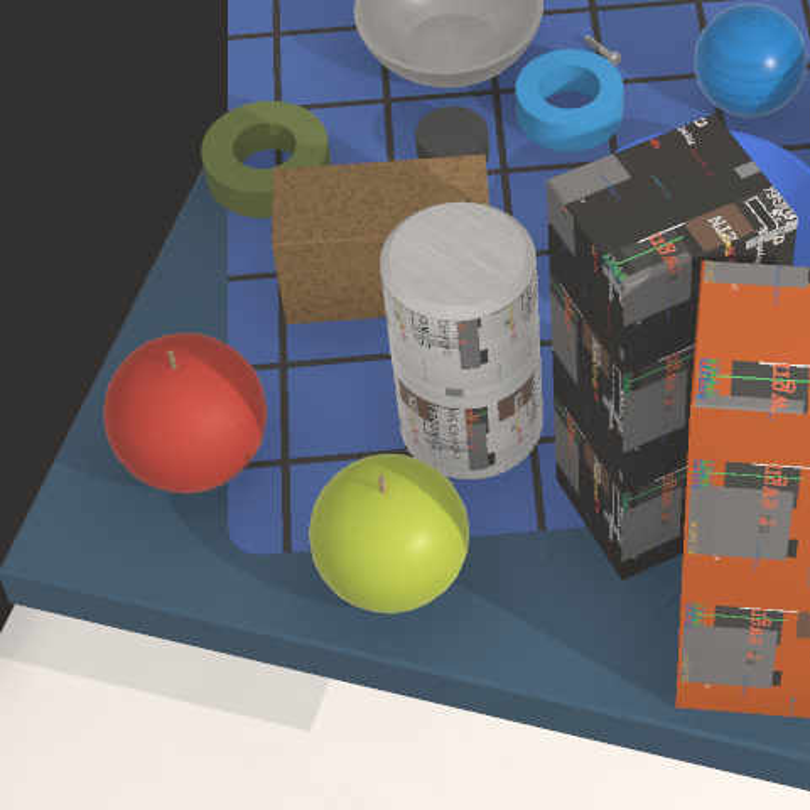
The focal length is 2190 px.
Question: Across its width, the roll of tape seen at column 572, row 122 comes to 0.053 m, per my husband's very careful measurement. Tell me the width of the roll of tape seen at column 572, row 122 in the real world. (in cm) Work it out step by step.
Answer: Physical size = 5.3 cm (as stated)
So the width is 5.3 cm.
